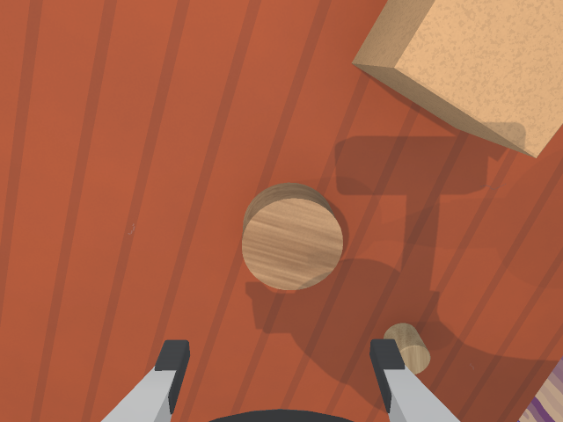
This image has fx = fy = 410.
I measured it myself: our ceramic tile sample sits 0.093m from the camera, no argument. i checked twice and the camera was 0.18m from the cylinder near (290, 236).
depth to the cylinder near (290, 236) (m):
0.18
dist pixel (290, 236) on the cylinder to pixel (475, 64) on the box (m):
0.096
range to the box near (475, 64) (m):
0.123
